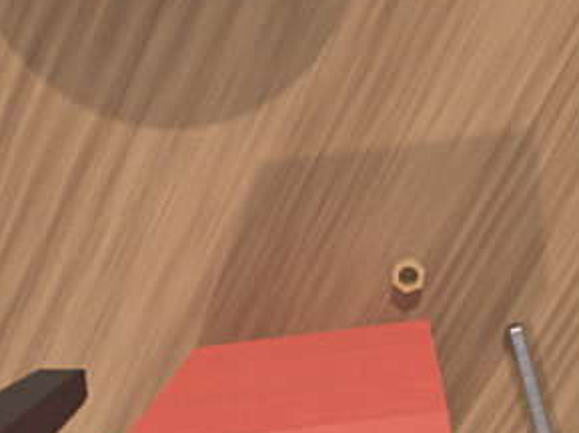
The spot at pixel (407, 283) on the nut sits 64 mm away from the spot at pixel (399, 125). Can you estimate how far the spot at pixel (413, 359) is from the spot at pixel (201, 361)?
Straight line: 86 mm.

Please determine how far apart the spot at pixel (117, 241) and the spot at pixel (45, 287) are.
I get 37 mm.

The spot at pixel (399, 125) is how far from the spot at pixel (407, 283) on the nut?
The answer is 64 mm.

